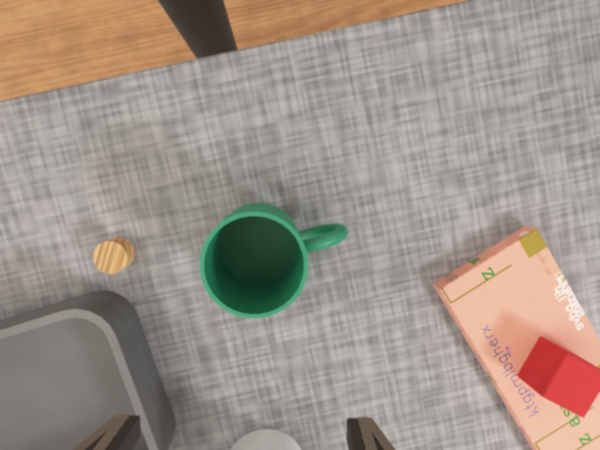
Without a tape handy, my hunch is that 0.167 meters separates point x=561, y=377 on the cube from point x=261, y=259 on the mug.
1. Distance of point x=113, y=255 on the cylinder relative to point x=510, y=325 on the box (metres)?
Around 0.351 meters
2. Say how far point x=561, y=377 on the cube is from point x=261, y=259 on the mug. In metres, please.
Around 0.267 meters
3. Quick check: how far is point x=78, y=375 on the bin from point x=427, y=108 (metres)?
Around 0.392 meters
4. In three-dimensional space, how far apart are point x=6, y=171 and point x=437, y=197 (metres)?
Around 0.377 meters
